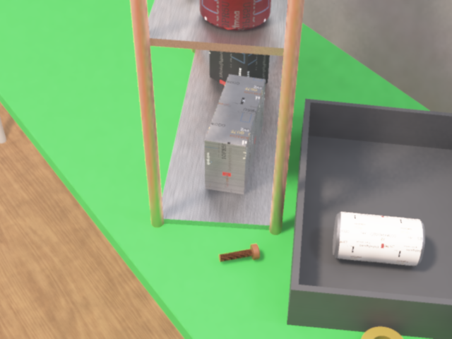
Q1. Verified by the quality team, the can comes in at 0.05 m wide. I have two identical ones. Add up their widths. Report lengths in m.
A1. 0.1

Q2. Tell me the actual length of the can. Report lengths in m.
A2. 0.1

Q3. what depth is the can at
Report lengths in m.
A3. 0.723

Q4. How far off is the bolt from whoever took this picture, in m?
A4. 0.739

